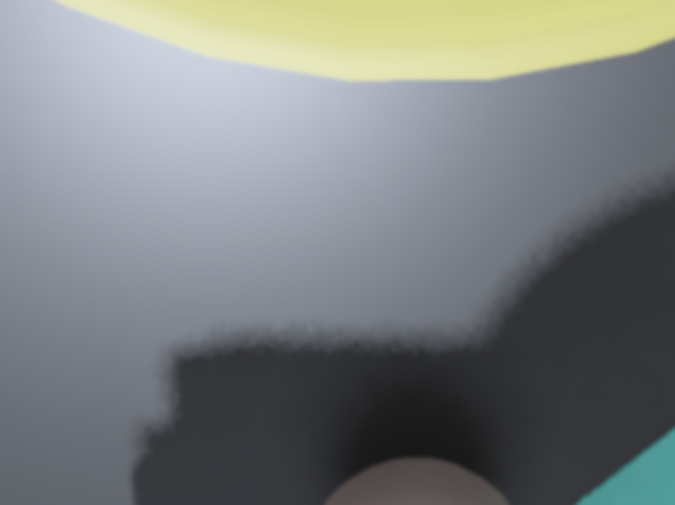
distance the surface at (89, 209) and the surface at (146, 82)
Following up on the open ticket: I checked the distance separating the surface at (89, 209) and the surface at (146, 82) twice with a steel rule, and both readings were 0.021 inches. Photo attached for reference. I think there's been a mix-up: it looks like 0.6 inches, not 0.021 inches.
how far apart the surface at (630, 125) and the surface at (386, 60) 1.3 inches
